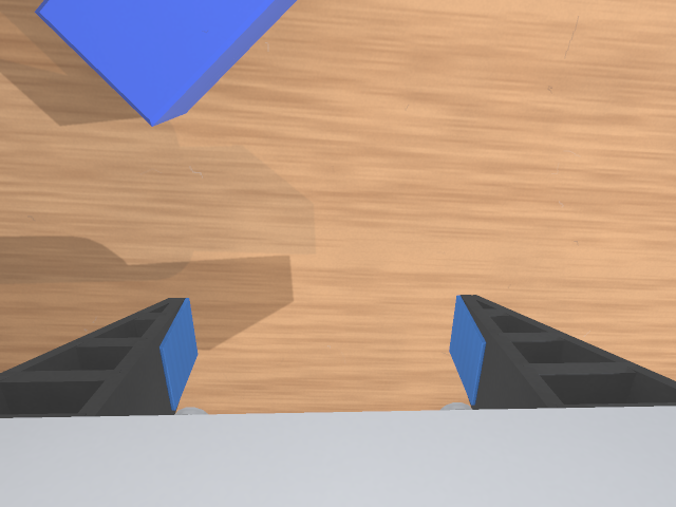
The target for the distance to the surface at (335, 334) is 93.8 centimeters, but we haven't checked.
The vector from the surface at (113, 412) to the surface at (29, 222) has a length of 10.2 centimeters.
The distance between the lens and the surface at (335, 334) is 16.6 centimeters.
